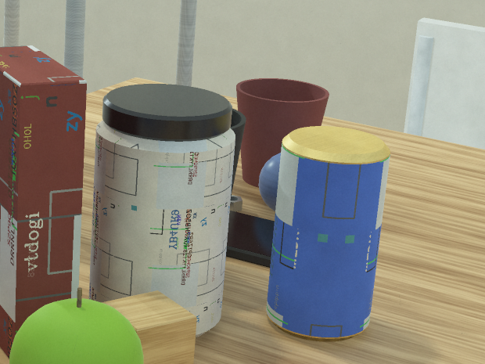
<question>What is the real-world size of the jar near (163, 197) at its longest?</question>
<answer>around 12.6cm</answer>
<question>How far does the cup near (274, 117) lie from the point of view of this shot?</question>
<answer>around 99.8cm</answer>
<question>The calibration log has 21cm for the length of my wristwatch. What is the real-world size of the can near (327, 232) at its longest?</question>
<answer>around 13.3cm</answer>
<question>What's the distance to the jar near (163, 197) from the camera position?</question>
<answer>around 70.6cm</answer>
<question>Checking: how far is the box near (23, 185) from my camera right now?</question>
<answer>around 67cm</answer>
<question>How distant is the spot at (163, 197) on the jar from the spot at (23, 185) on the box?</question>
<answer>around 8.4cm</answer>
